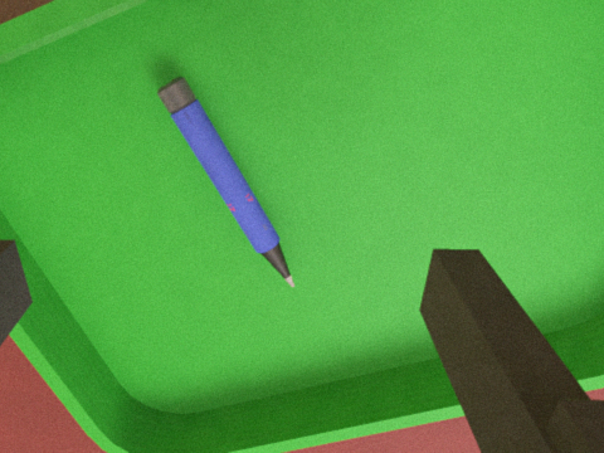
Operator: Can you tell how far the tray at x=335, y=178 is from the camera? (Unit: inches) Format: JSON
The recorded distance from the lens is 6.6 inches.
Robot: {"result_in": 6.6}
